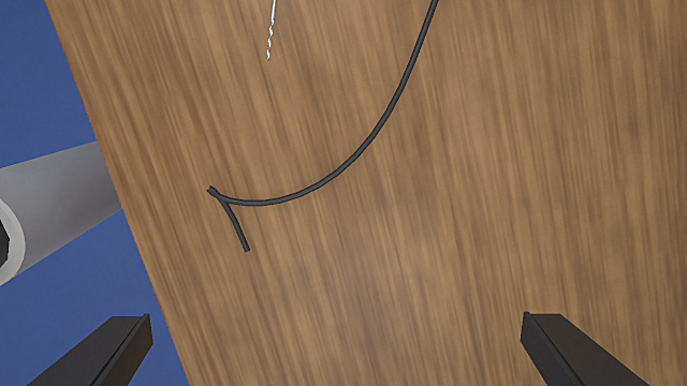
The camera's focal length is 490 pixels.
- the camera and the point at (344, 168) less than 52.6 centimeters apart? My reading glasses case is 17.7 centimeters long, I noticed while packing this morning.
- yep
